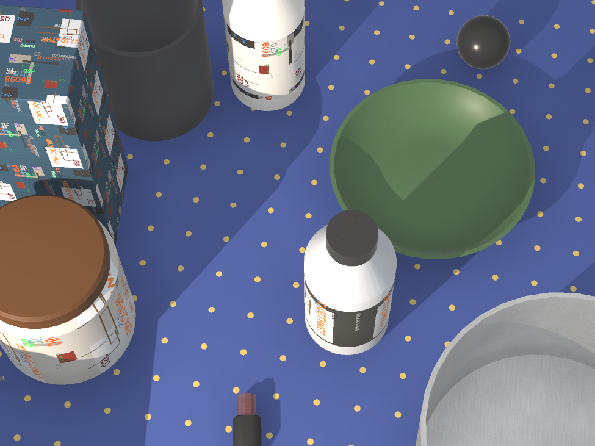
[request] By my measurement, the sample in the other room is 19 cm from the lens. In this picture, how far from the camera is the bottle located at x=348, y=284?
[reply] 72.9 cm.
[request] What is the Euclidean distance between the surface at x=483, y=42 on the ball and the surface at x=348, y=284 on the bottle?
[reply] 24.4 cm.
